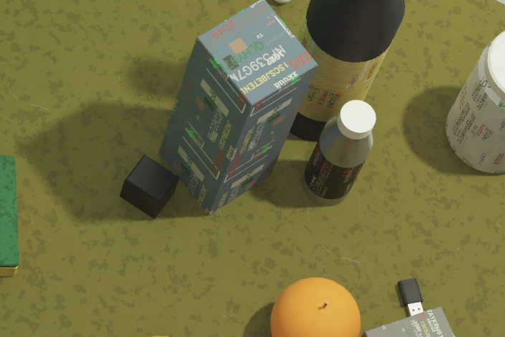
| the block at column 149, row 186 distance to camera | 1.97 m |
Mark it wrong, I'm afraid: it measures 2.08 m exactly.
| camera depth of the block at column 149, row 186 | 2.08 m |
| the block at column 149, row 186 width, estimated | 0.04 m |
